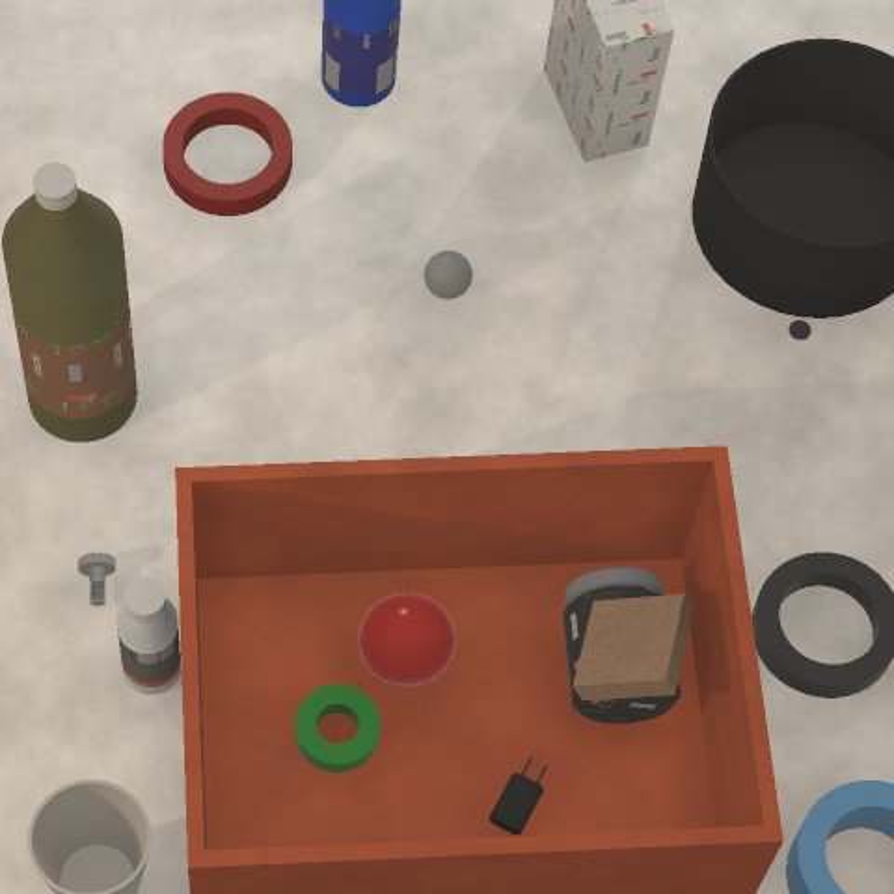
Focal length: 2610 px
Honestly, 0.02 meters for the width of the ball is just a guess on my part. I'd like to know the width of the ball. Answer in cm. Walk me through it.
Distance from the camera ≈ 211.8 cm
Endpoints: (431, 291), (465, 257)
Size in pixels = √((465 − 431)² + (291 − 257)²) = 48 px
Real size = distance from the camera × size in pixels / focal length = 211.8 × 48 / 2610 = 3.9 cm
